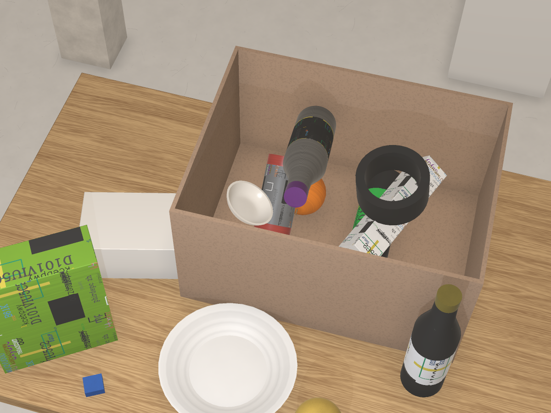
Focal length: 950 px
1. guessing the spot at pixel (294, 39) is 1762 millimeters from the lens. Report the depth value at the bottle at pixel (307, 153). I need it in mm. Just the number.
1282
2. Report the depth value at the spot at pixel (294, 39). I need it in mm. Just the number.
2761
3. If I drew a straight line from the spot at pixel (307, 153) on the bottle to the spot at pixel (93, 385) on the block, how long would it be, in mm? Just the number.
428
